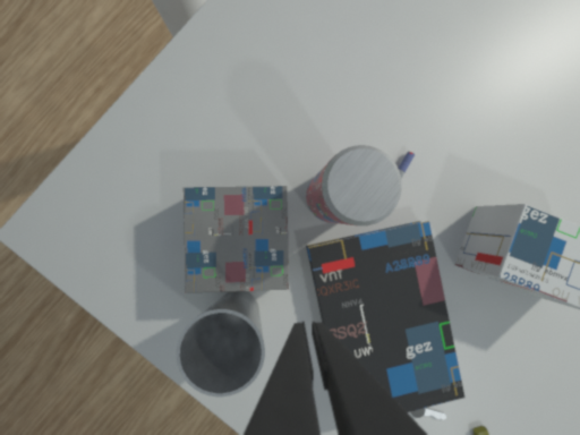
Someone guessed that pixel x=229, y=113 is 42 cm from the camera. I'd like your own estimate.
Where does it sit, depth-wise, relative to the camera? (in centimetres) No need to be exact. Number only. 33
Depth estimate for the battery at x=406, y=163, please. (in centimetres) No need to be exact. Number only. 33
